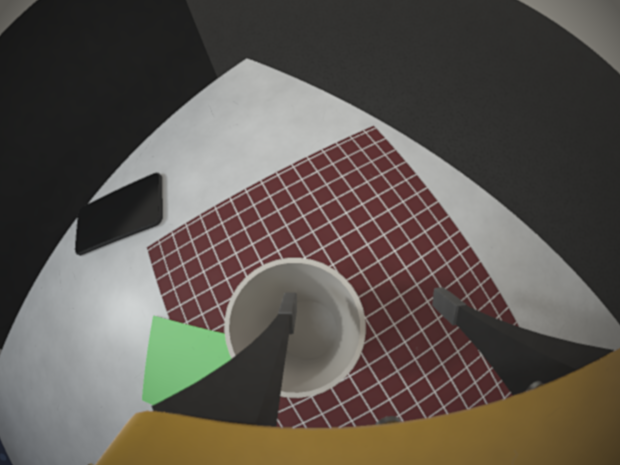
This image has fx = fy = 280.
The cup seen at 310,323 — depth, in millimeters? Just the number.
237
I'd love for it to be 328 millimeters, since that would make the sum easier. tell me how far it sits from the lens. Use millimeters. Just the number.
237
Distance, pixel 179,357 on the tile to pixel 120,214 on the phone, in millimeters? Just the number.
193
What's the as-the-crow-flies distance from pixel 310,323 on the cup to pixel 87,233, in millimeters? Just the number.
314
